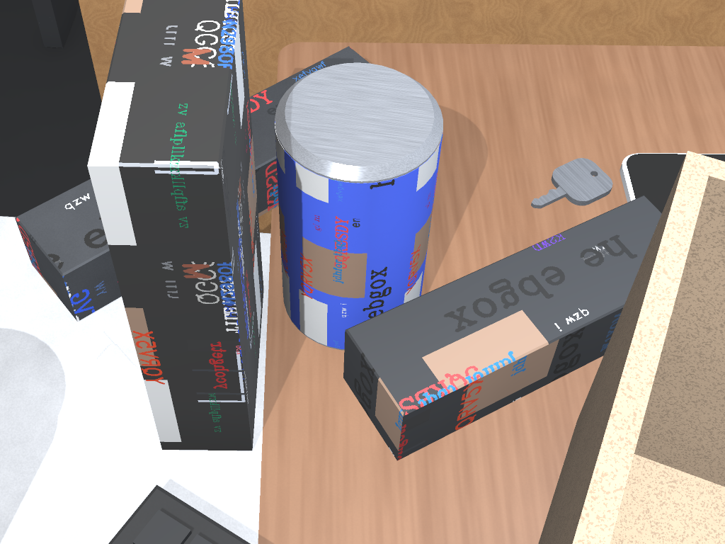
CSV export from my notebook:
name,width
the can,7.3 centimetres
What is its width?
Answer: 7.3 centimetres.
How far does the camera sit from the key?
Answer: Around 61.1 centimetres.
